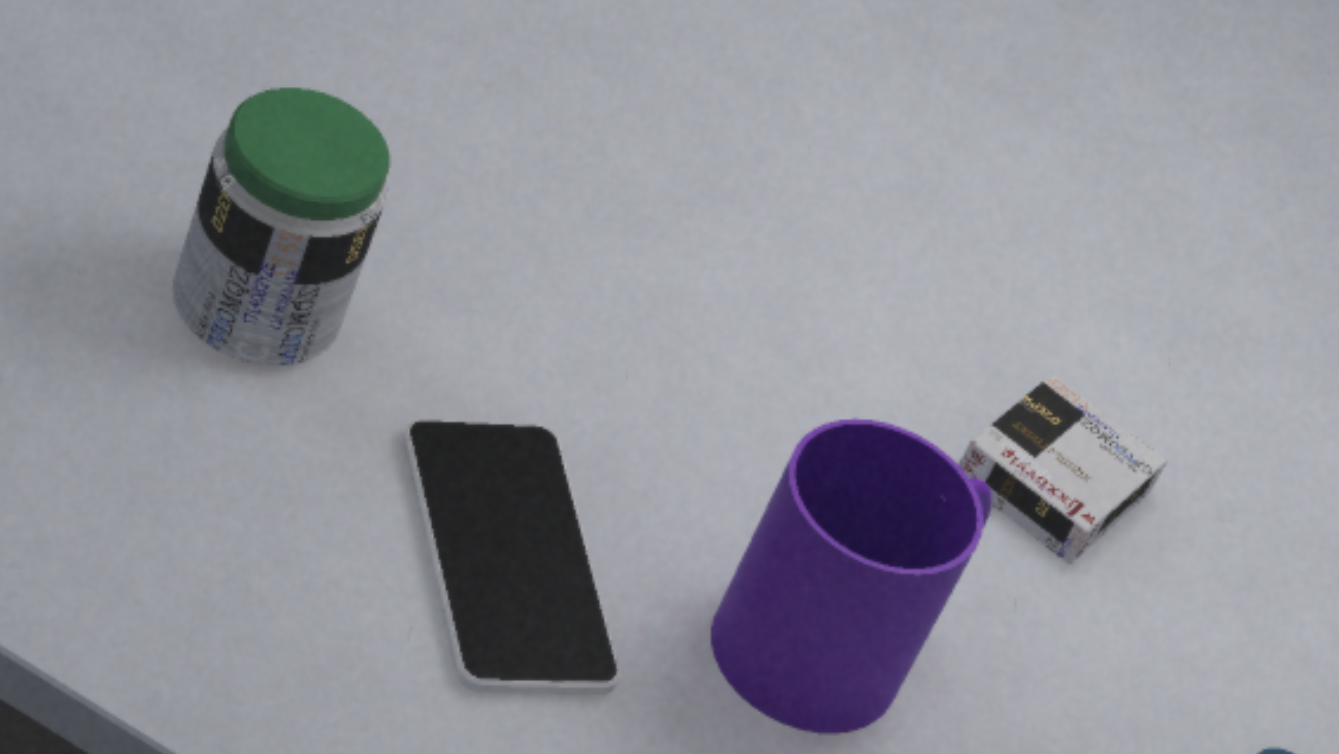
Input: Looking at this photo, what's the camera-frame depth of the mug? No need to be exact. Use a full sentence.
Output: Relative to the camera, the mug sits at a depth of 1.7 m.
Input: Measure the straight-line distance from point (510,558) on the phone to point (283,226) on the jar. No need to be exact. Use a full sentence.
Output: The straight-line distance between point (510,558) on the phone and point (283,226) on the jar is 0.2 m.
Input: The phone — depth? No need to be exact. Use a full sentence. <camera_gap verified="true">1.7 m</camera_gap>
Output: The z-distance from the camera to the phone is 1.7 m.
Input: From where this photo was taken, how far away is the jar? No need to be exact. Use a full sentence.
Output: Along the camera's viewing axis, the jar is 1.7 m out.
